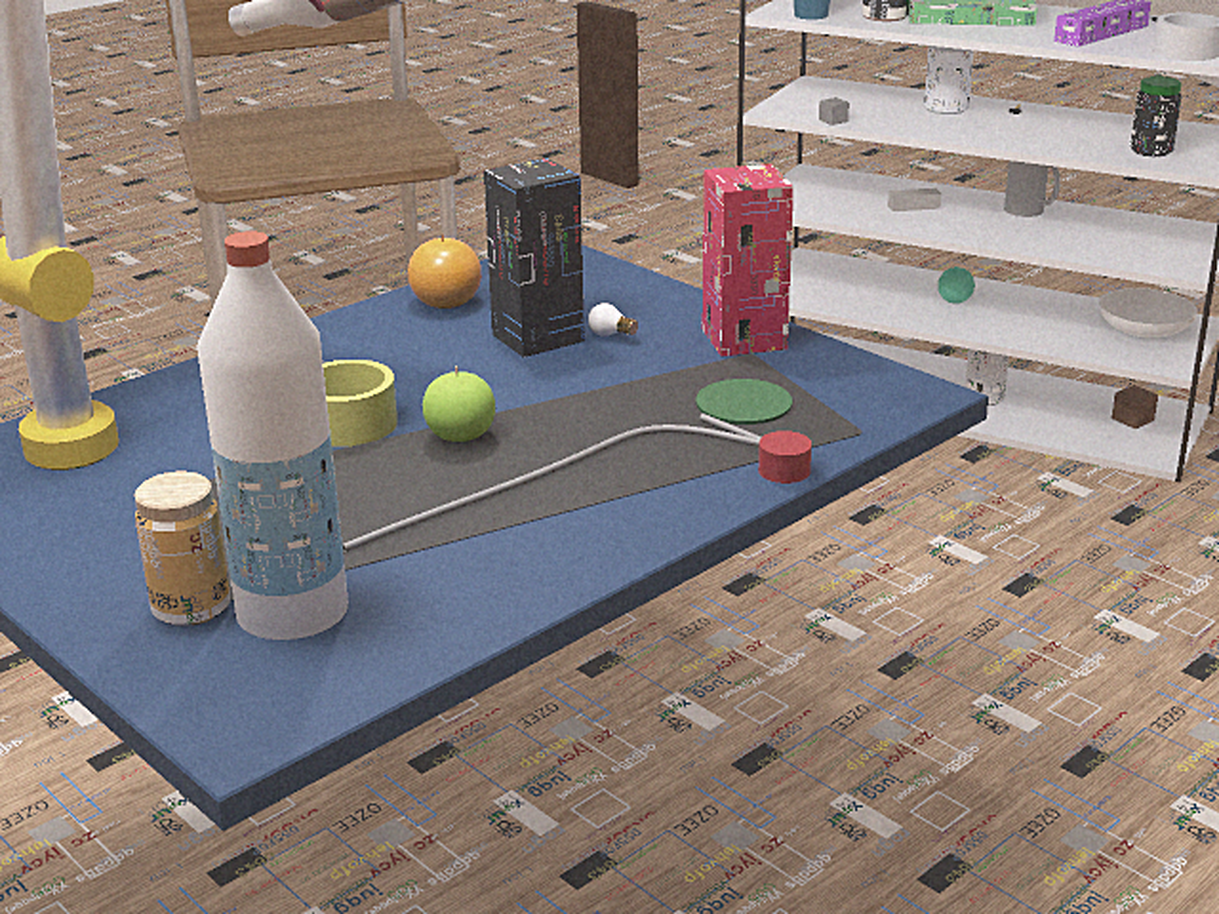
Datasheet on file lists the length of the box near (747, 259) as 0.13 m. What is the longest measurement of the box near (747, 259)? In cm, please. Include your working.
True span ≈ 13.0 cm (from the question)
Answer: 13.0 cm
